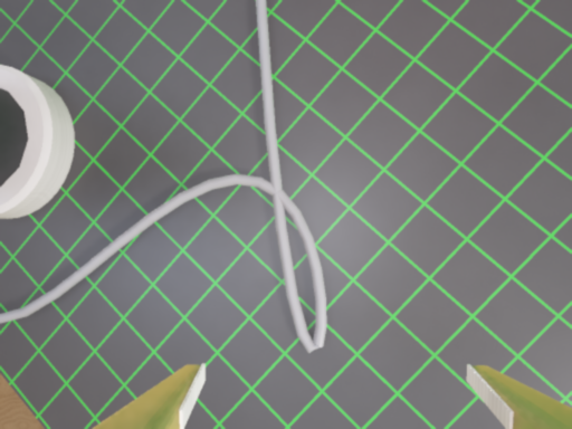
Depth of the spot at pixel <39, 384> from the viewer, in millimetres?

About 227 mm

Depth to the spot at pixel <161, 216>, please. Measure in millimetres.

About 215 mm

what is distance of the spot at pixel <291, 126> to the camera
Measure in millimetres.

About 208 mm

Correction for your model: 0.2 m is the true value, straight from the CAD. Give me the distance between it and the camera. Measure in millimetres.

200 mm

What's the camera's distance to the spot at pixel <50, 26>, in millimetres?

About 232 mm

